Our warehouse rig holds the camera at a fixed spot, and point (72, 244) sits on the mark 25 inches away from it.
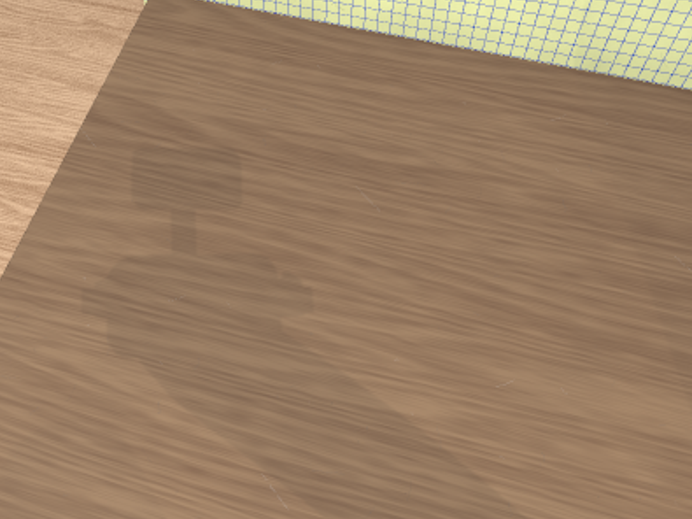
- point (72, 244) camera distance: 25 inches
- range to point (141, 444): 22 inches
